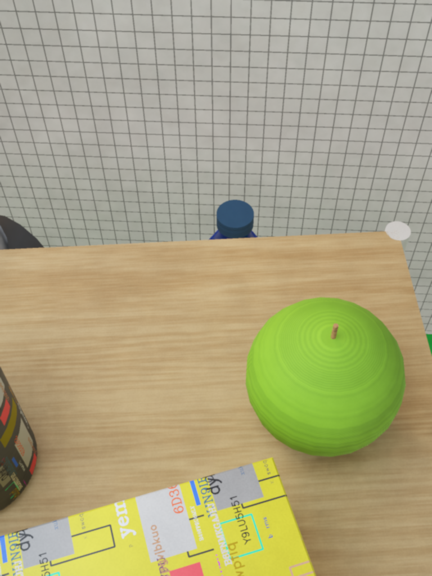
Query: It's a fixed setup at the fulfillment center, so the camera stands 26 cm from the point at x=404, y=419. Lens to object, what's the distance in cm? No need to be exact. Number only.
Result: 26
